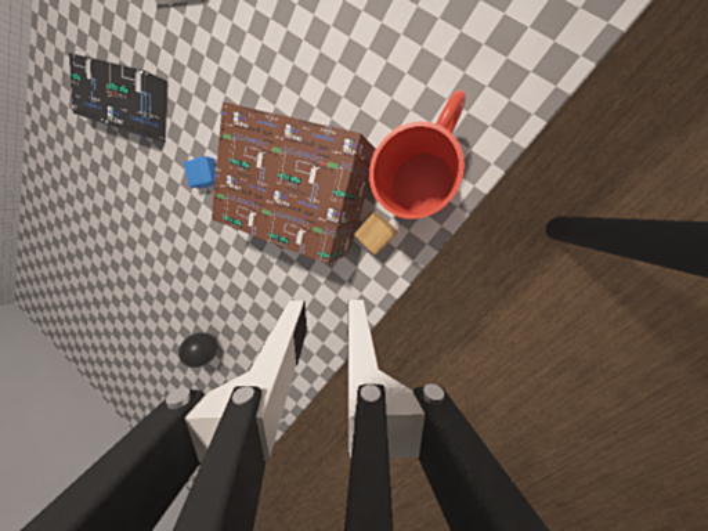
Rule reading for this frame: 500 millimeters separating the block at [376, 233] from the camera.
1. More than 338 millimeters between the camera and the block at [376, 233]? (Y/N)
Y
